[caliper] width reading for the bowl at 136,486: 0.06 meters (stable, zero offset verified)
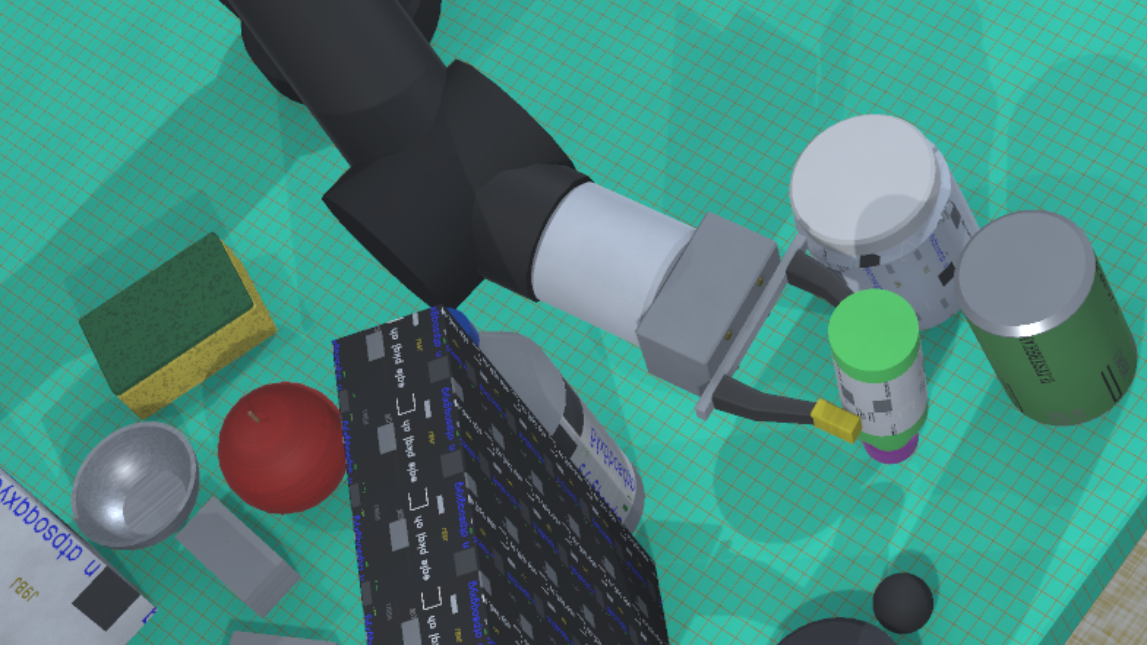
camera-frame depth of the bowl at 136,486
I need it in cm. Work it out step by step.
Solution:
Actual size ≈ 6.0 cm (your figure)
Edges: (73, 485), (198, 485)
Size in pixels = 198 − 73 = 125 px
Focal length ≈ 3130 px
Depth = focal length × actual size ÷ size in pixels = 3130 × 6.0 ÷ 125 = 150.2 cm
